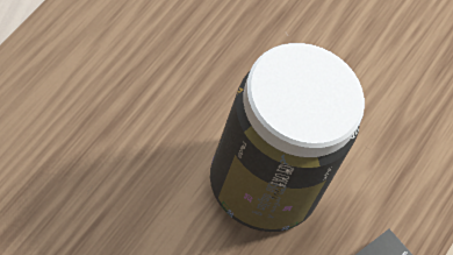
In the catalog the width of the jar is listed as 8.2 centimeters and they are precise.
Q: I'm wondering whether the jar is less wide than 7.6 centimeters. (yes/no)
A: no
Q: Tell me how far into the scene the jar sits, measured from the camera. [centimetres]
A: Depth: 67.3 centimeters.
